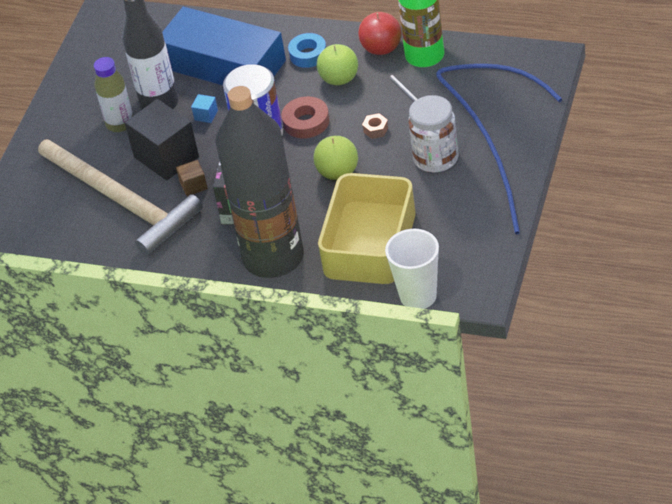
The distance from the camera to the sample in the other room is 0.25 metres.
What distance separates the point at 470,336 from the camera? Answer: 3.77 metres
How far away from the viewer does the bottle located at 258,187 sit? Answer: 2.66 metres
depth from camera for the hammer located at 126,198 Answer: 2.9 metres
